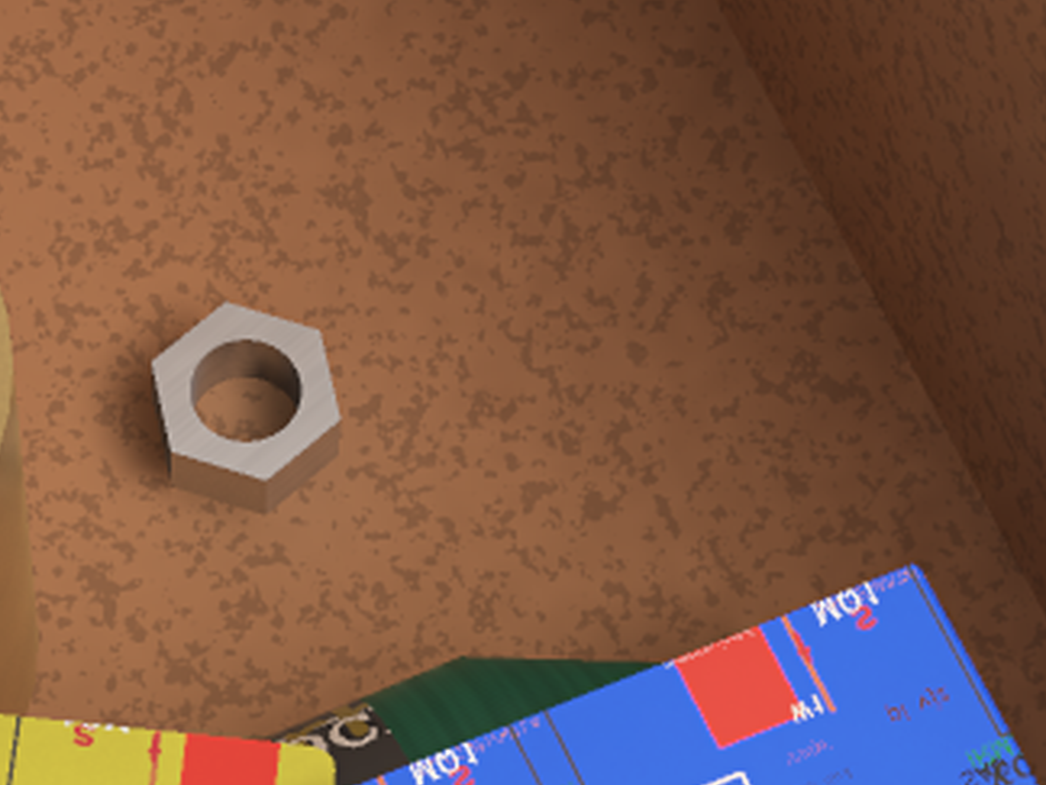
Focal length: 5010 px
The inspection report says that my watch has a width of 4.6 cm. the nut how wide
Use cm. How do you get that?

Depth ≈ 74.3 cm
Endpoints: (159, 428), (332, 389)
Apparent span = √((332 - 159)² + (428 - 389)²) = 177 px
Actual span = depth × apparent span / focal length = 74.3 × 177 / 5010 = 2.6 cm
